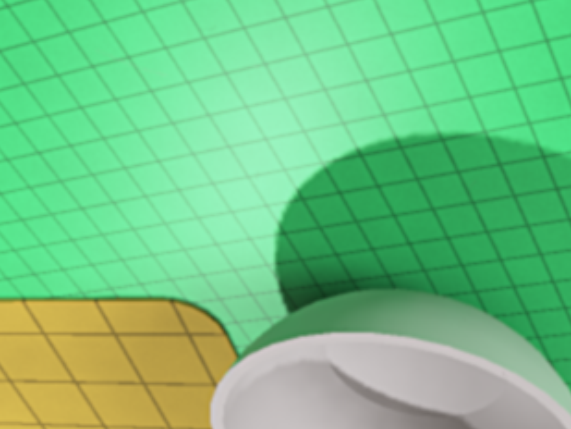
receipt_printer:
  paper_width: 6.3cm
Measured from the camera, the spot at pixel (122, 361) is 31.1cm away.
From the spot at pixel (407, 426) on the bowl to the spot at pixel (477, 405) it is 2.1cm.
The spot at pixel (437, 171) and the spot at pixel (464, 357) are 3.9cm apart.
